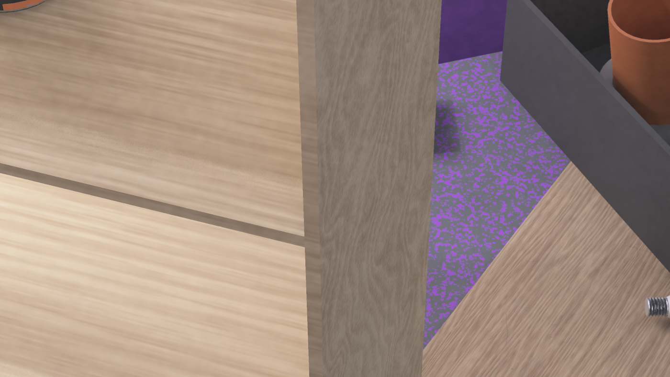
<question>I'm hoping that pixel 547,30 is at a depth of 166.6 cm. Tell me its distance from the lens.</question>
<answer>140.5 cm</answer>
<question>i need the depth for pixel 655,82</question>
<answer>136.1 cm</answer>
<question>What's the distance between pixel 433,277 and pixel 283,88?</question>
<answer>54.9 cm</answer>
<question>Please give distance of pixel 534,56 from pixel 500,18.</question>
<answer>33.3 cm</answer>
